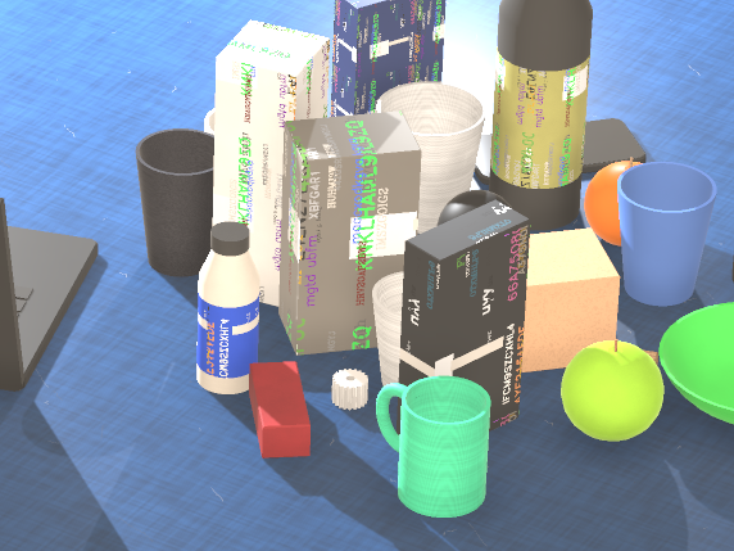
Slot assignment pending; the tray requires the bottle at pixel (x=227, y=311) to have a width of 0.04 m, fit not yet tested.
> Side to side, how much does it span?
Approx. 0.05 m
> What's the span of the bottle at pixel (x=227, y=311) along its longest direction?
Approx. 0.14 m
